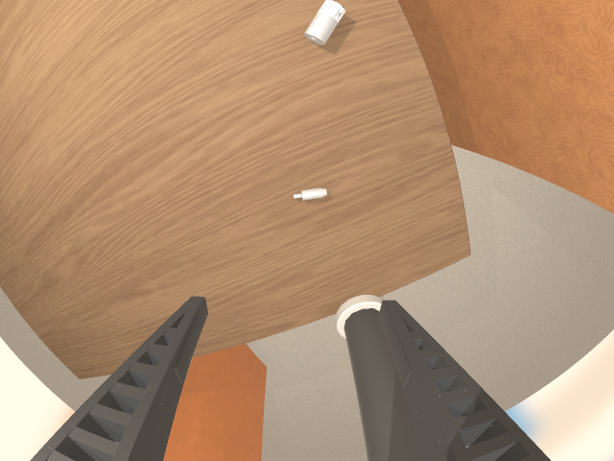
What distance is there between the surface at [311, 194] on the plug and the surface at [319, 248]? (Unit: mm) 83 mm.
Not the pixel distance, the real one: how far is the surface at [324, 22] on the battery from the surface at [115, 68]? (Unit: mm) 270 mm.
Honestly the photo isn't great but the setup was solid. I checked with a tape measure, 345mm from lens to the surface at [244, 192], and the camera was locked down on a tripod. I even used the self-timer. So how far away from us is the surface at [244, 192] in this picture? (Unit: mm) 345 mm.
